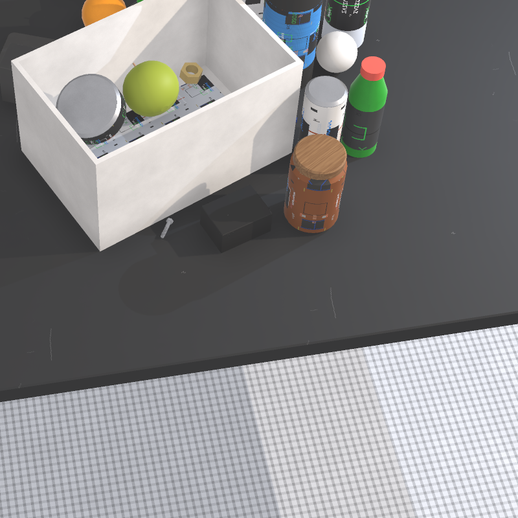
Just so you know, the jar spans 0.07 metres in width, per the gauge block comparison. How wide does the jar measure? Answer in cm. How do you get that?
Physical span ~ 7.0 cm (your figure)
There's nothing to calculate: the width is 7.0 cm.
